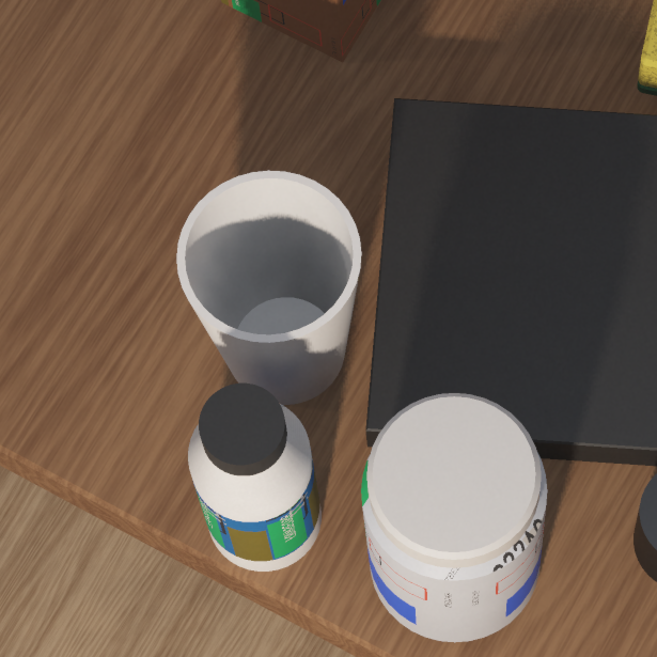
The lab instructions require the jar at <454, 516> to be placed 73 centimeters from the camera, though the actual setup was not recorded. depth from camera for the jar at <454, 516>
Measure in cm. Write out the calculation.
True size ≈ 6.3 cm
Edge pixels: (363, 517), (544, 517)
Size in the image = 544 - 363 = 181 px
Focal length ≈ 2730 px
Depth = focal length × true size / size in the image = 2730 × 6.3 / 181 = 95.0 cm
